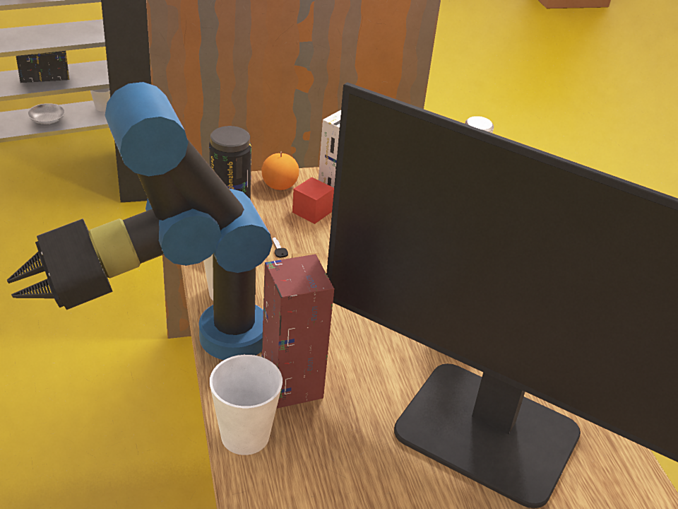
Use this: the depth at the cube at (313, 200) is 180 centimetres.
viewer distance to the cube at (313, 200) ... 180 centimetres.
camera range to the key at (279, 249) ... 174.7 centimetres.
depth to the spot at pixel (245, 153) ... 175.7 centimetres.
